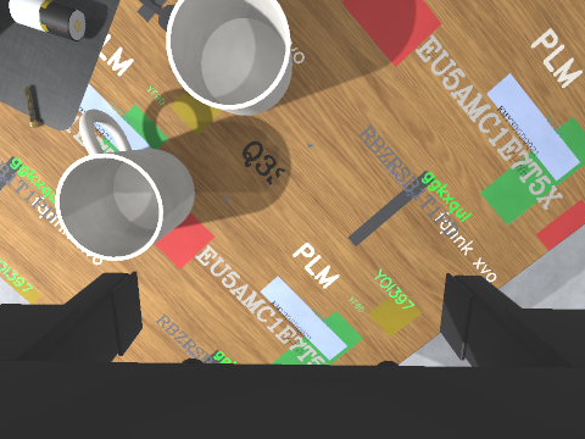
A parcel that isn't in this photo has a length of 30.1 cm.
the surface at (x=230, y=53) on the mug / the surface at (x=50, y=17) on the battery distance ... 14.8 cm
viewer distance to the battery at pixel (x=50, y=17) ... 30.2 cm
